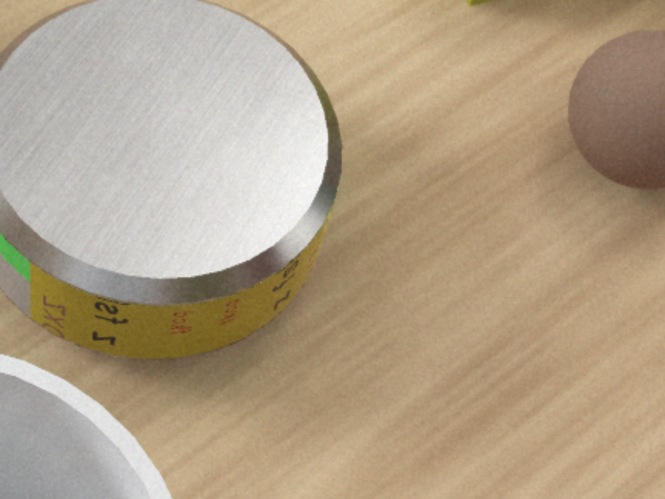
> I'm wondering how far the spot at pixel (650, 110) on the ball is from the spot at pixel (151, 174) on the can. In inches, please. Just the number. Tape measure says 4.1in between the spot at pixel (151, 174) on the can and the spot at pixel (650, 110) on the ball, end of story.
4.1
